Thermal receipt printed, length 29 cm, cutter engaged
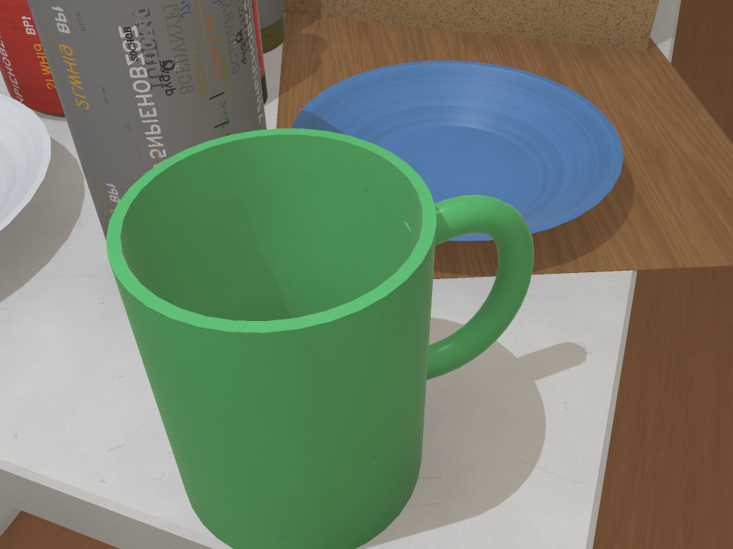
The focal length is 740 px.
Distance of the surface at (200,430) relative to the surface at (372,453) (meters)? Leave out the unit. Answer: 0.041
